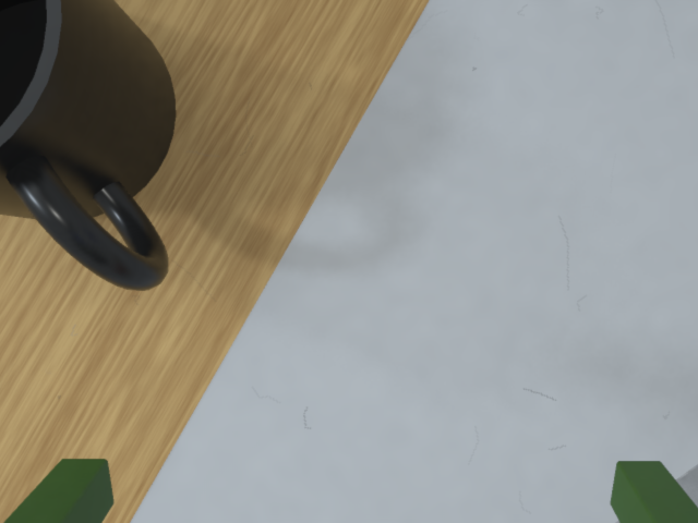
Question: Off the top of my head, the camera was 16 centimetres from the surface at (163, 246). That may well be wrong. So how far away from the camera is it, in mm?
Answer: approx. 184 millimetres

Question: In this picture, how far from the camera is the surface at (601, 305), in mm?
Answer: approx. 212 millimetres

